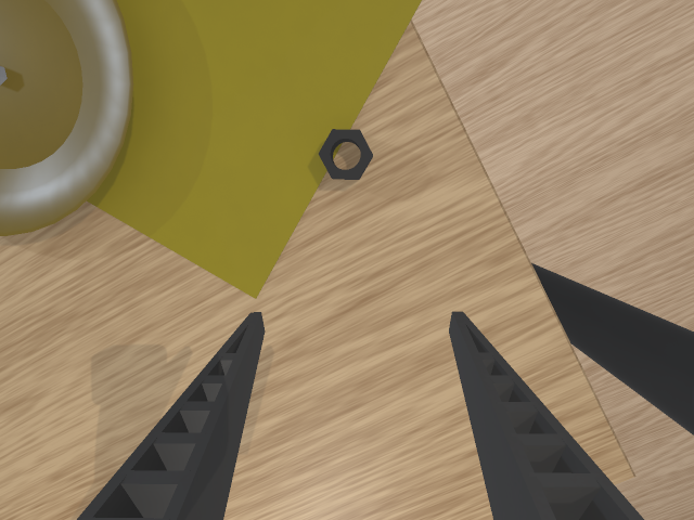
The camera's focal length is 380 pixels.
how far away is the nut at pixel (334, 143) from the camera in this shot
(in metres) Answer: Roughly 0.252 meters
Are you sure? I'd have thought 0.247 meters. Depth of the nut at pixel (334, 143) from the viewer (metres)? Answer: Roughly 0.252 meters
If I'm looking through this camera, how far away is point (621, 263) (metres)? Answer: Roughly 0.864 meters
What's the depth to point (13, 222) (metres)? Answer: Roughly 0.275 meters
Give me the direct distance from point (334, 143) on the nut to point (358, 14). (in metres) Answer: Roughly 0.089 meters
